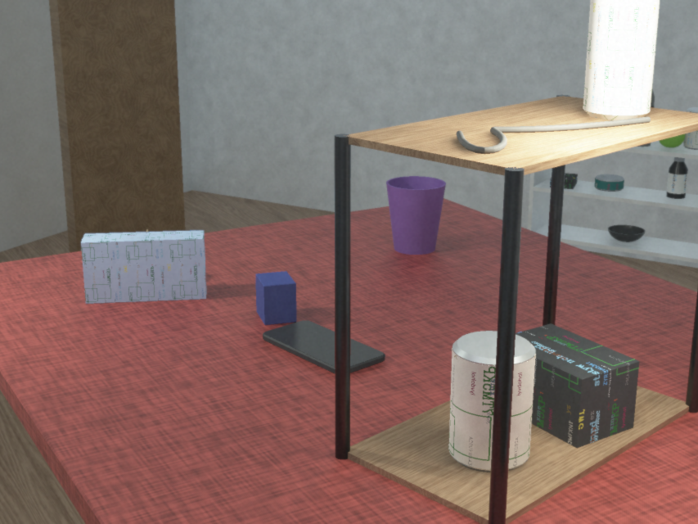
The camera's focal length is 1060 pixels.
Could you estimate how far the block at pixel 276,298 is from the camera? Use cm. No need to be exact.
Estimated at 130 cm.
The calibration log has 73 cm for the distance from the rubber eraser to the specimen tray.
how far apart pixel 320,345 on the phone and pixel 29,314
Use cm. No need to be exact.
approx 39 cm
